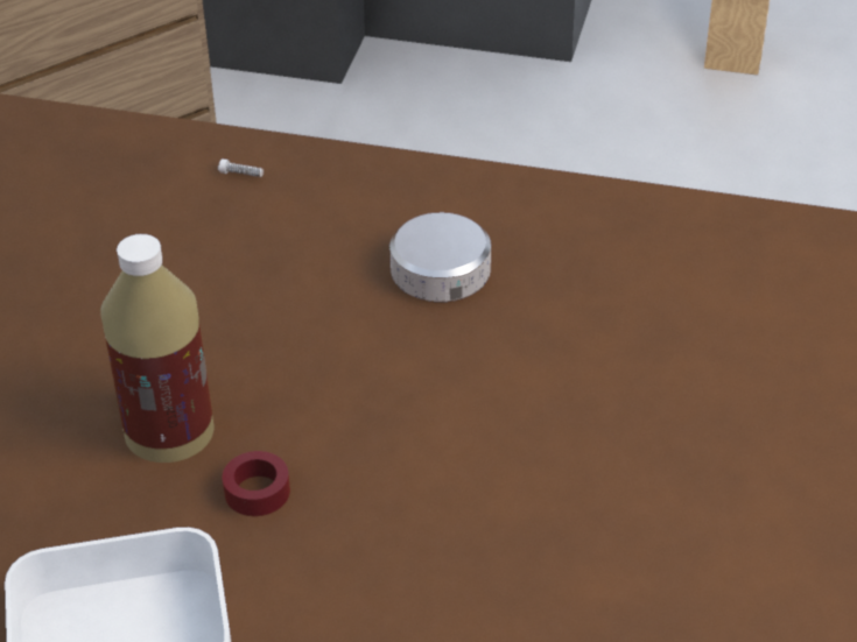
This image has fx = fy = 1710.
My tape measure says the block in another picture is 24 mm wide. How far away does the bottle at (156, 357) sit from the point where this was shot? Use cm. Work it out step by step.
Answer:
Real size ≈ 6.8 cm
Edges: (108, 356), (201, 339)
Size in the image = √((201 − 108)² + (356 − 339)²) = 95 px
Distance = focal length × real size / size in the image = 1710 × 6.8 / 95 = 122.4 cm
